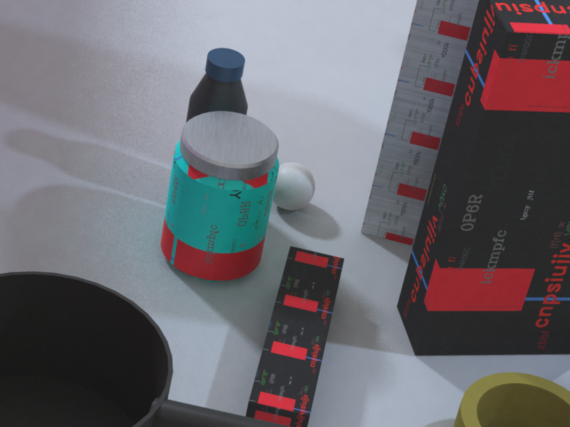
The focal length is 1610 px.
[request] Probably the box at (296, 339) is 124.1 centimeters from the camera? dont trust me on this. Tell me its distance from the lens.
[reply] Its depth is about 116.2 centimeters.
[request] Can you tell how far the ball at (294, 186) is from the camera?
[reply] The ball at (294, 186) sits about 132.4 centimeters away.
